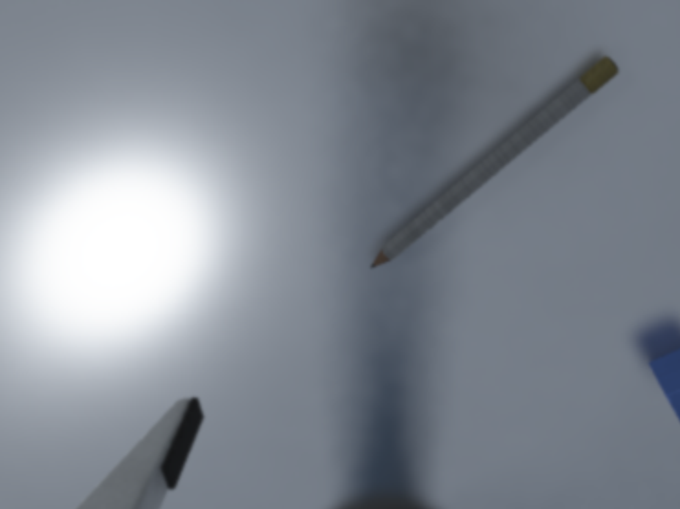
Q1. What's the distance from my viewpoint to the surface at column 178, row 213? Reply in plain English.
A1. That's 0.258 m.

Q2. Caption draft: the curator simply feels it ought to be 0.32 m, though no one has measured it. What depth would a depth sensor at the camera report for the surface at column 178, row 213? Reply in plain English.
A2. I'd estimate 0.258 m.

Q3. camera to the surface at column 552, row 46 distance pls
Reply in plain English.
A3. I'd say 0.208 m.

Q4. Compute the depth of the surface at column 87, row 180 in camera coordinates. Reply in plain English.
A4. Roughly 0.254 m from the viewpoint.

